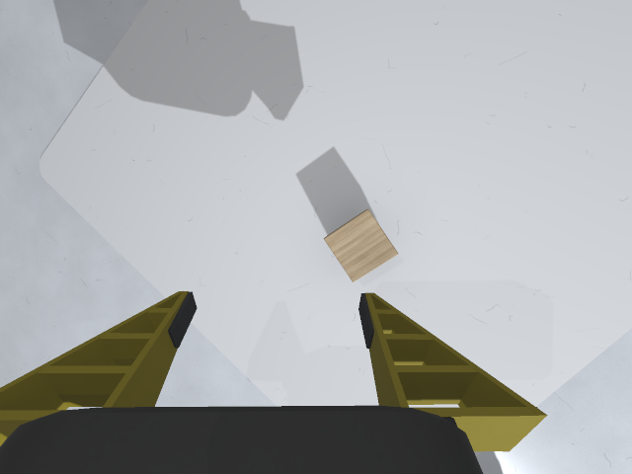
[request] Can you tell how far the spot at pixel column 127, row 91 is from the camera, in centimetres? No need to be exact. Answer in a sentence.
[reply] The depth is 18 centimeters.
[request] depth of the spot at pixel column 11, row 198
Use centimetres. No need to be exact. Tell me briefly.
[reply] Close to 20 centimeters.
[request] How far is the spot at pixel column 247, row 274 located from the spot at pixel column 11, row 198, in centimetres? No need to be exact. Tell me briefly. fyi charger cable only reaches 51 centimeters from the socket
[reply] 19 centimeters or so.
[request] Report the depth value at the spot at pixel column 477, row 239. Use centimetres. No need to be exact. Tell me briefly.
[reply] Depth: 16 centimeters.
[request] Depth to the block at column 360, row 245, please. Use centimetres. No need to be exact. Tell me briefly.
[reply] Roughly 14 centimeters.
